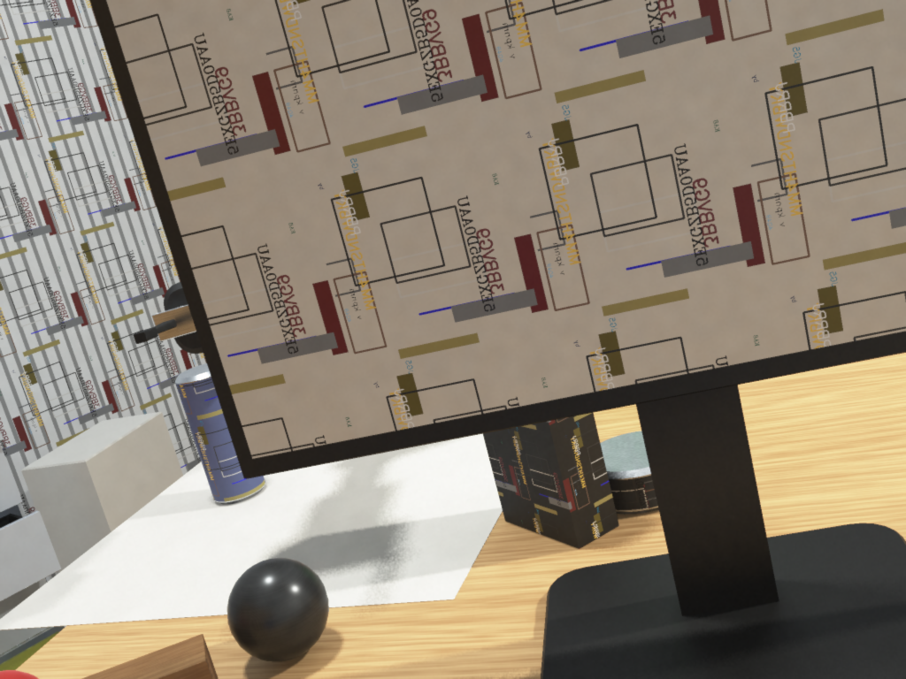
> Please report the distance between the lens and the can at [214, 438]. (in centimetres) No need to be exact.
Around 96 cm.
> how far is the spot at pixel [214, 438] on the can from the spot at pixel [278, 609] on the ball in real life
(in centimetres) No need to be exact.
Around 36 cm.
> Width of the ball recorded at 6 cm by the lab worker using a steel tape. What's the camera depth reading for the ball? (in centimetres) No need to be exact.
Around 59 cm.
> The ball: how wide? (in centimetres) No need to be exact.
6 cm.
